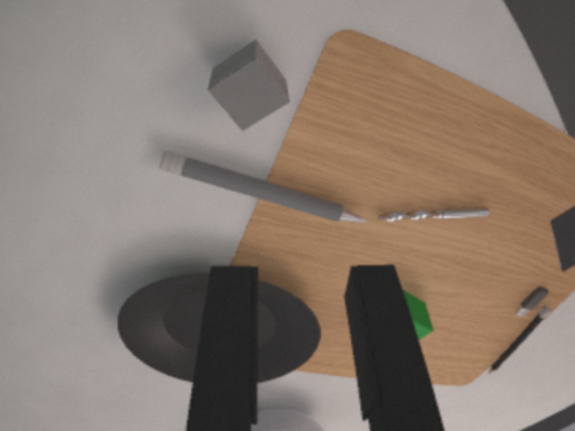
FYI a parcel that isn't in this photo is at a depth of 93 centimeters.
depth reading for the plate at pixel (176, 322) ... 37.1 centimeters
